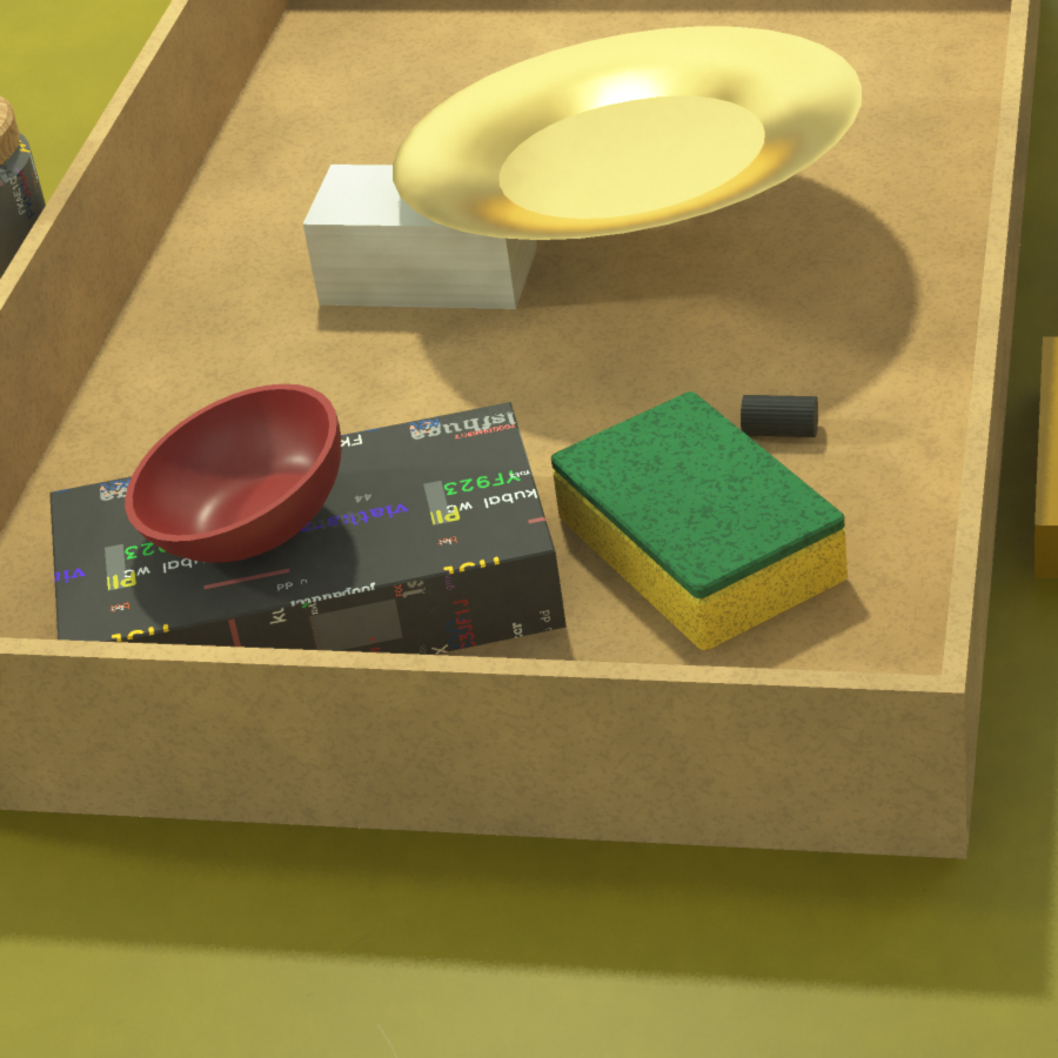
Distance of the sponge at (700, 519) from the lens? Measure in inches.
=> Roughly 37.8 inches from the viewpoint.
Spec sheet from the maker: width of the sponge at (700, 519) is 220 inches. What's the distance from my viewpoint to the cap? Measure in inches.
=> Somewhere near 40.8 inches.
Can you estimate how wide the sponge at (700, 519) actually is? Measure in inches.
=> It looks closer to 2.9 inches, so I'd double-check that 220 inches.
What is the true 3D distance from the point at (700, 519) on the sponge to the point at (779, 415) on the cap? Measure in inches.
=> Around 3.6 inches, point to point.
